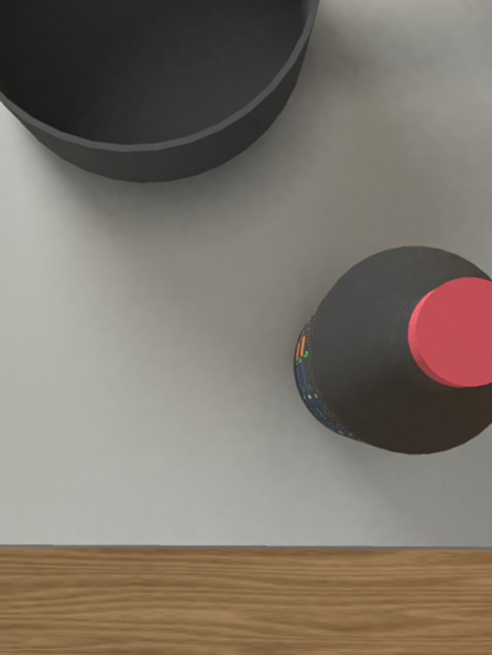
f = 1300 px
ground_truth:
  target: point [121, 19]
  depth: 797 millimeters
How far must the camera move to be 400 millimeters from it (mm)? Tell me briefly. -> That comes to 397 millimeters.
